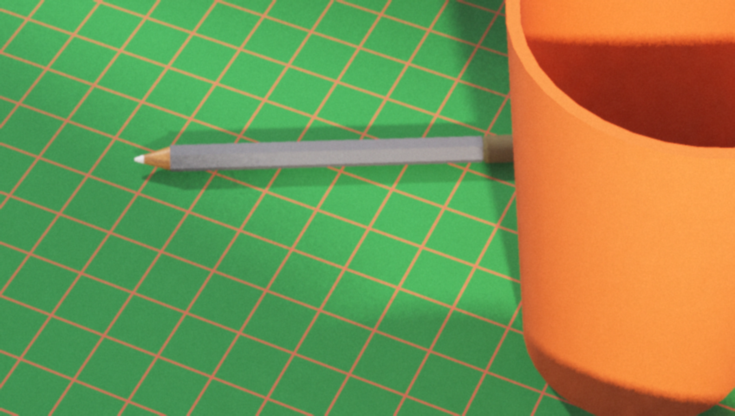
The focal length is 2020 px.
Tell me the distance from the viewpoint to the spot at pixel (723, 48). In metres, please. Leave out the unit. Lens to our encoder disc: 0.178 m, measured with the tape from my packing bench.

0.484

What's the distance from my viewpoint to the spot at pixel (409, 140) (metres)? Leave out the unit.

0.551

